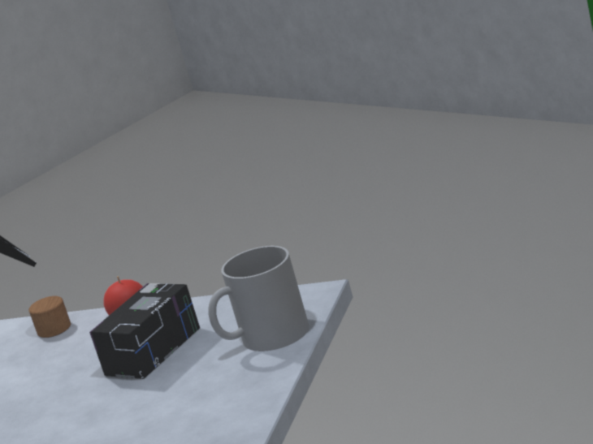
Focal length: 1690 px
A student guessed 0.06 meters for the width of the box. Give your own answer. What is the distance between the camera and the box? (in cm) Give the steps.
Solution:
Actual span ~ 9.0 cm
Opposite edges: (123, 304), (168, 356)
Apparent span = sqrt((168 - 123)**2 + (356 - 304)**2) = 69 px
Depth = focal length * actual span / apparent span = 1690 * 9.0 / 69 = 220.4 cm
